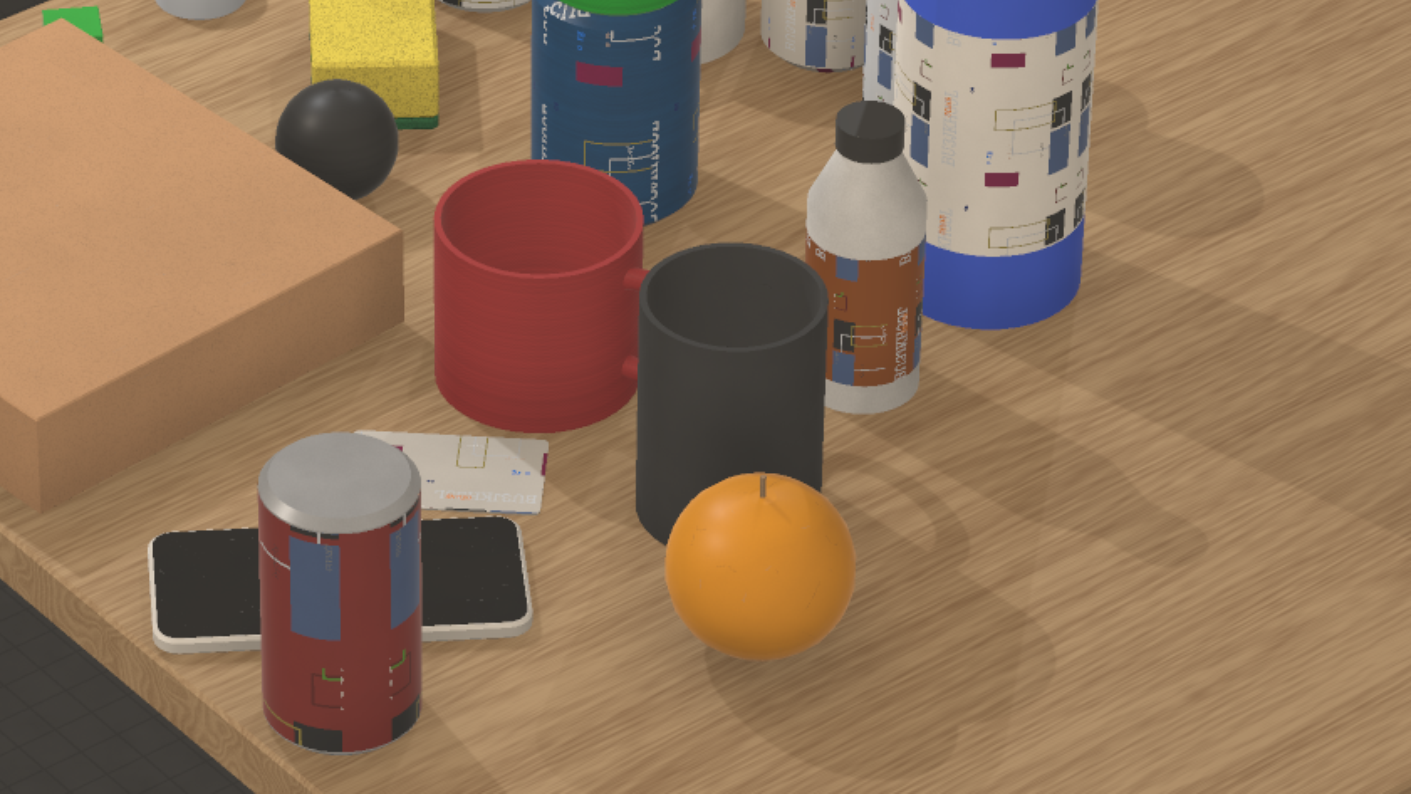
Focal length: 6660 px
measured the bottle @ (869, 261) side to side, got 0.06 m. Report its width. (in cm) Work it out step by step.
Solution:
Real size = 6.0 cm (given)
There's nothing to calculate: the width is 6.0 cm.
